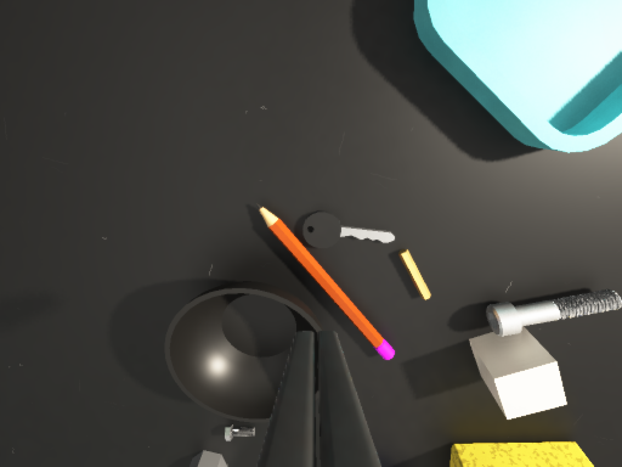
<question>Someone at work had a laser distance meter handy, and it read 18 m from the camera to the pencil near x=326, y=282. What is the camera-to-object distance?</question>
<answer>I think there's been a mix-up: it looks like 18.5 cm, not 18 m.</answer>
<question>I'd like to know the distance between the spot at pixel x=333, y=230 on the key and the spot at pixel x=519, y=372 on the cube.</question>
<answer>12.8 cm</answer>
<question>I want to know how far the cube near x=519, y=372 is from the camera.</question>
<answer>17.1 cm</answer>
